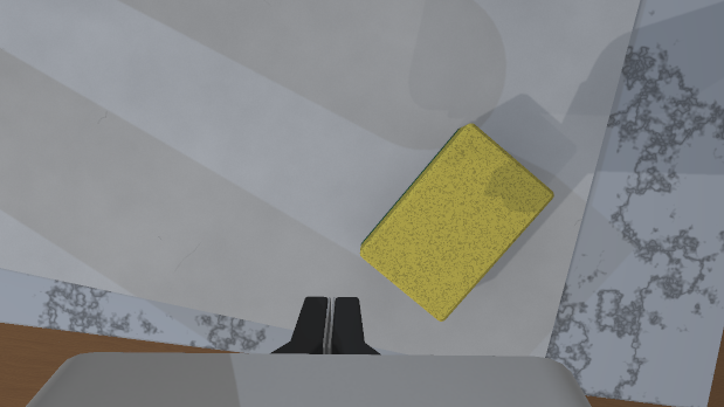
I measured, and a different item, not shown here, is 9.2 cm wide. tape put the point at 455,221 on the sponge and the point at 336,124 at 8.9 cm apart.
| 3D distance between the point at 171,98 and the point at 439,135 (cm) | 15.9 |
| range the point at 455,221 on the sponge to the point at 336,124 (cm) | 8.9 |
